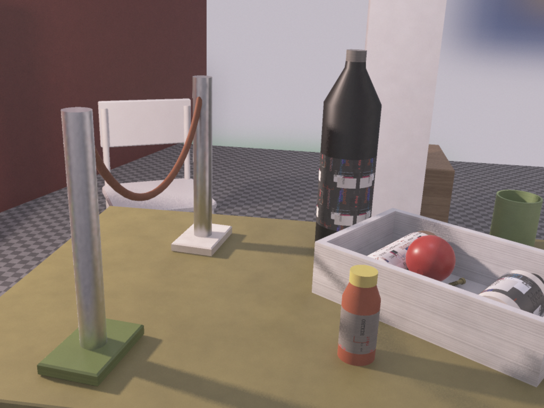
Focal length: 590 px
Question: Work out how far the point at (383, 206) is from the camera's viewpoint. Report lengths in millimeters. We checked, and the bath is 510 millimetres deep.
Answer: 2281 millimetres.

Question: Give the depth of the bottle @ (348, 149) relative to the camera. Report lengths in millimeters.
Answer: 873 millimetres.

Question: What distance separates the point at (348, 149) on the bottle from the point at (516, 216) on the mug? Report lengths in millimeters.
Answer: 298 millimetres.

